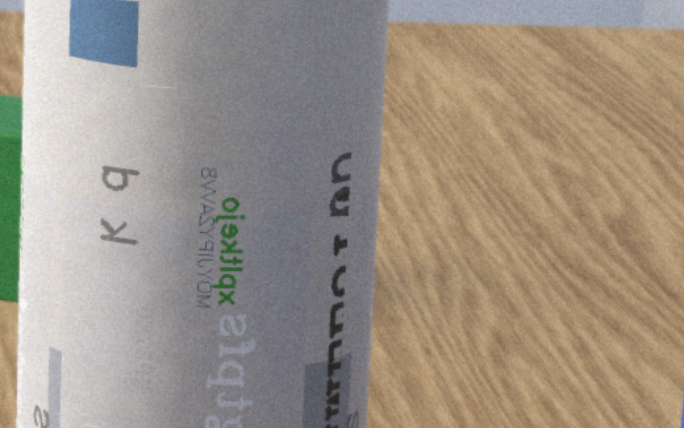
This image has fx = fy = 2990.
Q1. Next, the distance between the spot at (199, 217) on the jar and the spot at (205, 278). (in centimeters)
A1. 1

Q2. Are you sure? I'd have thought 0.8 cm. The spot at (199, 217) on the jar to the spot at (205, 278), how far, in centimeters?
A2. 1

